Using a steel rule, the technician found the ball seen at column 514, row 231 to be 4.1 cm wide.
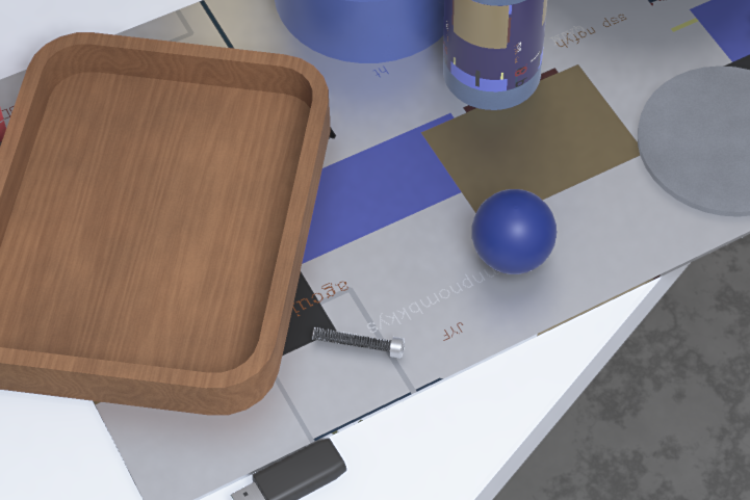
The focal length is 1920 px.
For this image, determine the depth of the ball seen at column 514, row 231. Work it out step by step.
Real span = 4.1 cm (from the question)
Edge pixels: (471, 231), (555, 231)
Span in pixels = 555 - 471 = 84 px
Depth = focal length * real span / span in pixels = 1920 * 4.1 / 84 = 93.7 cm
